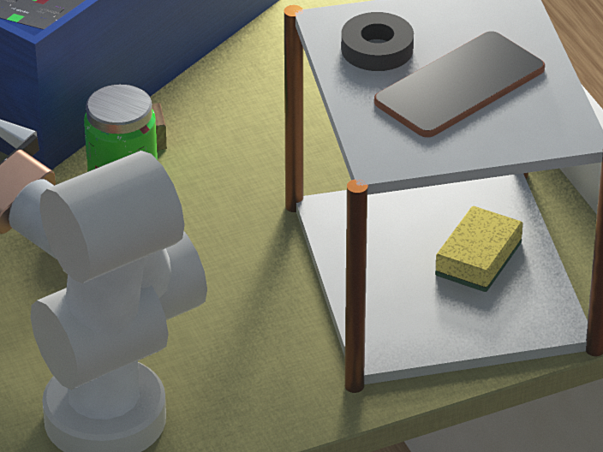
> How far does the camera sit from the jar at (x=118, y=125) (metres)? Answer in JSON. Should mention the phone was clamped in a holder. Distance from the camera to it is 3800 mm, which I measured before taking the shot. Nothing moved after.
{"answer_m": 3.8}
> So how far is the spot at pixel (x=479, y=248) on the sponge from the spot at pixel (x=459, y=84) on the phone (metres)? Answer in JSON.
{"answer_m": 0.29}
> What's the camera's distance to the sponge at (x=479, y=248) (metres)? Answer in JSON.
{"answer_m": 3.72}
